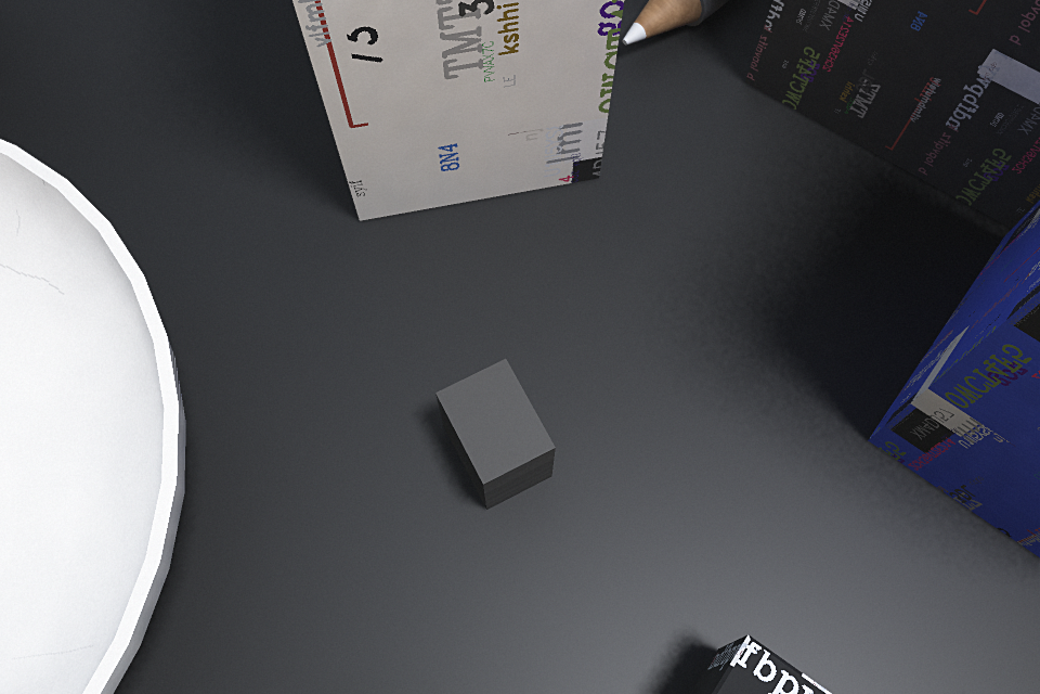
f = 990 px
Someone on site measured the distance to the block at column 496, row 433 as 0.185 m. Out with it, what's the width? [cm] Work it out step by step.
Depth = 18.5 cm (your figure)
Opposite edges: (458, 453), (535, 413)
Apparent size = sqrt((535 - 458)**2 + (453 - 413)**2) = 87 px
Actual size = depth * apparent size / focal length = 18.5 * 87 / 990 = 1.6 cm
